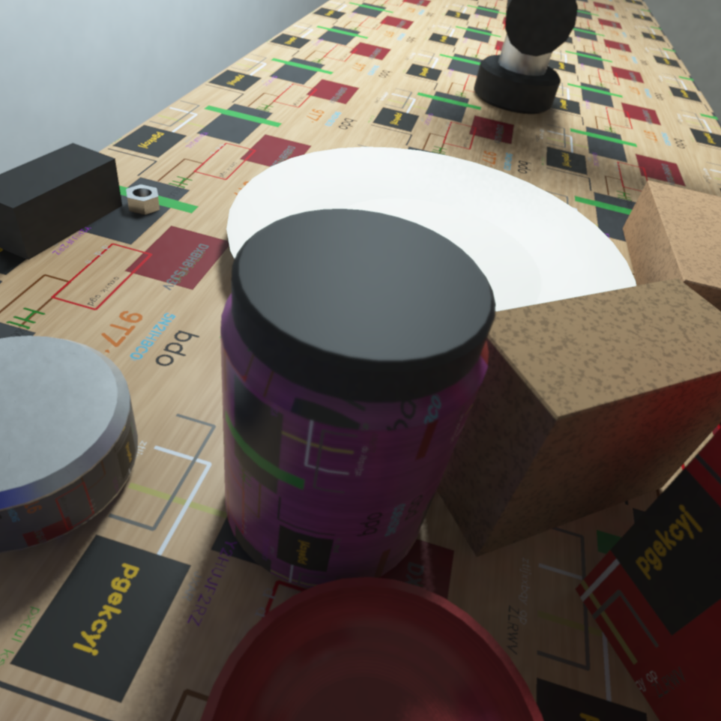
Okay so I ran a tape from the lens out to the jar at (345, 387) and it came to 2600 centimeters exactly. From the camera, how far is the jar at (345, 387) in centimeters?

About 14 centimeters, going by the photo. Is 2600 centimeters a typo?

